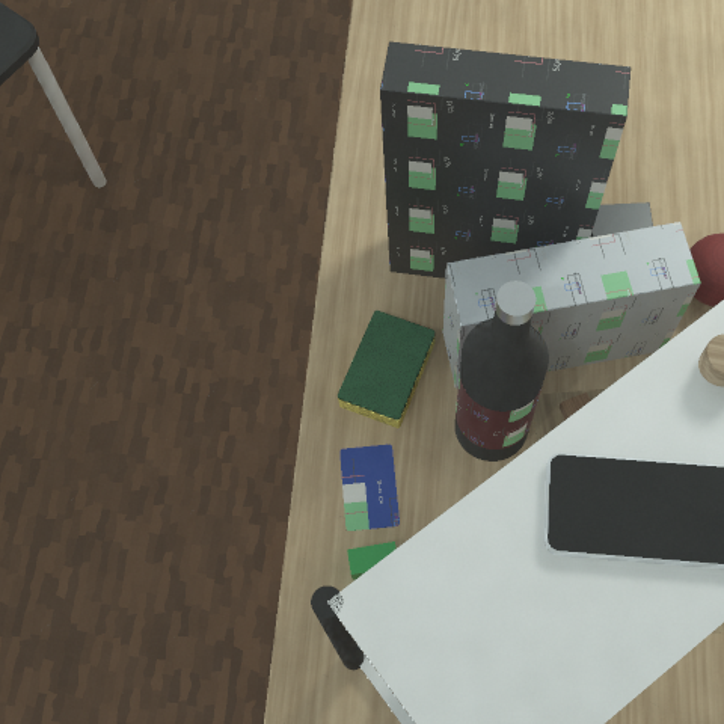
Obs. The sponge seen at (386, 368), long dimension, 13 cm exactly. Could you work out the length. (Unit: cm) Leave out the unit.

13

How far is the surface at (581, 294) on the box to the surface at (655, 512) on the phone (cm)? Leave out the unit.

34.6

